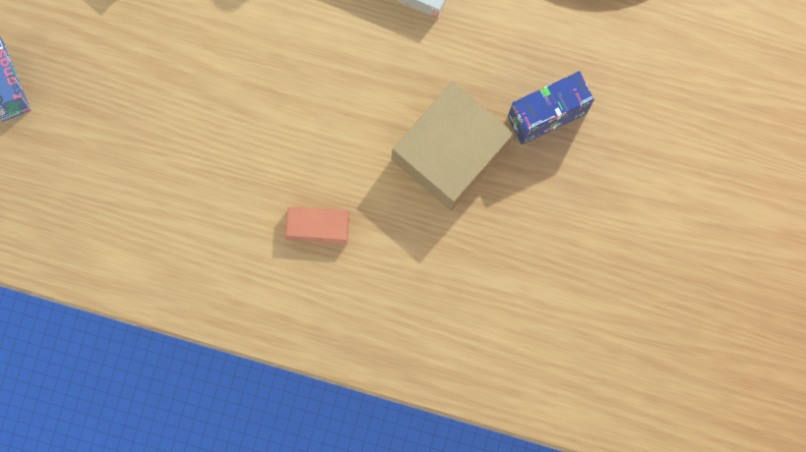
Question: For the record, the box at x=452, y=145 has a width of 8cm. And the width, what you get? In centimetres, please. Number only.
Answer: 8

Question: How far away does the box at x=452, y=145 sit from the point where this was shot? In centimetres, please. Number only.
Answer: 219

